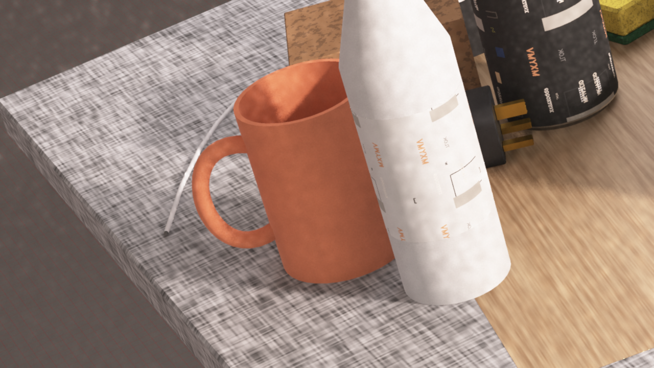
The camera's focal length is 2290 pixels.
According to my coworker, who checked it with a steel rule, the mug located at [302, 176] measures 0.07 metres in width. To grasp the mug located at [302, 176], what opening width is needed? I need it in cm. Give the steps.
Physical size ≈ 7.0 cm (your figure)
No estimate is needed, so the answer is 7.0 cm.
